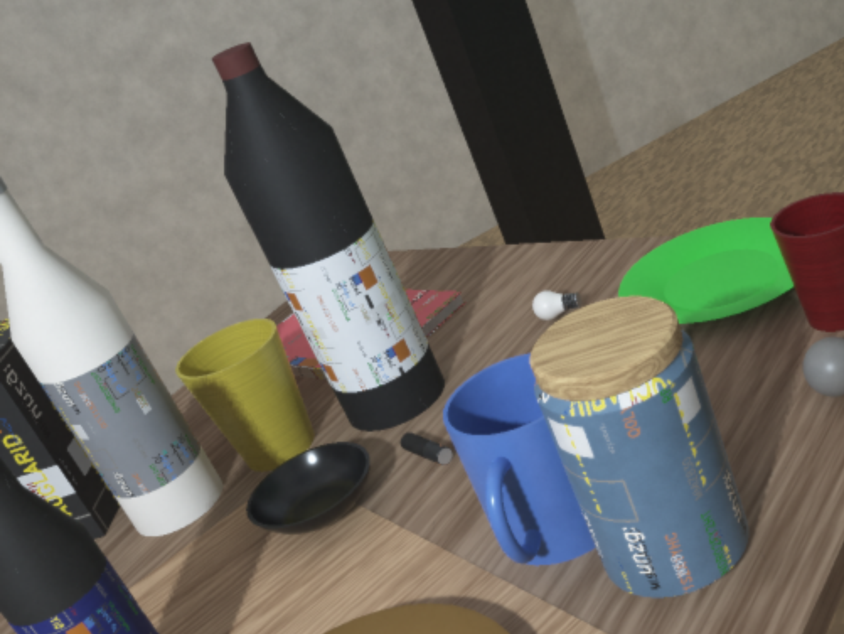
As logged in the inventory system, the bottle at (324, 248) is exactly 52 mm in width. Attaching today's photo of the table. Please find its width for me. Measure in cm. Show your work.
Physical size ≈ 5.2 cm (given)
Answer: 5.2 cm
